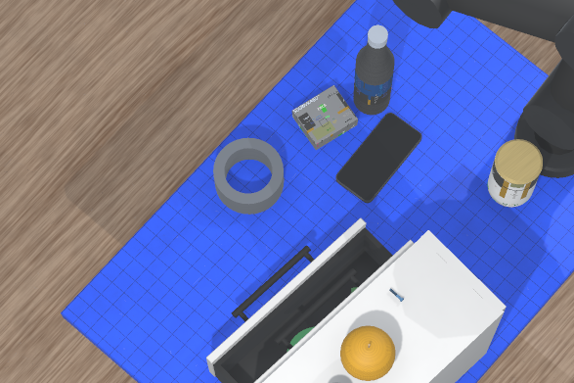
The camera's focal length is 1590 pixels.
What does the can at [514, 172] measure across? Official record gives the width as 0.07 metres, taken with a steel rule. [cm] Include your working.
True span = 7.0 cm (from the question)
No estimate is needed, so the answer is 7.0 cm.
